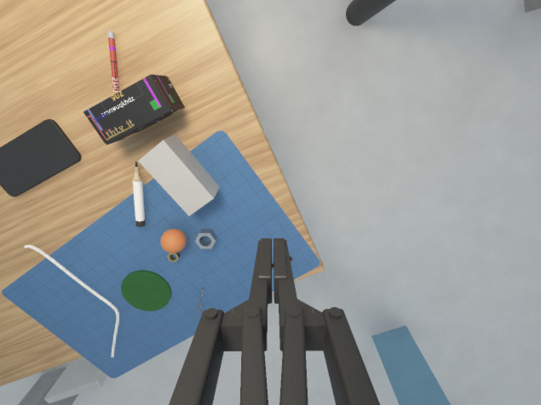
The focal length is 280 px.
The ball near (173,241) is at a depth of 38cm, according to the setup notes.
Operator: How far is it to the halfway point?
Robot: 19cm.
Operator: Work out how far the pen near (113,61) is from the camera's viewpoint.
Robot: About 32.2cm.
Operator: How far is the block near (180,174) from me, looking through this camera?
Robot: About 33.3cm.
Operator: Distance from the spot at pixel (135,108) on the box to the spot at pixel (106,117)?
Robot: About 3.3cm.
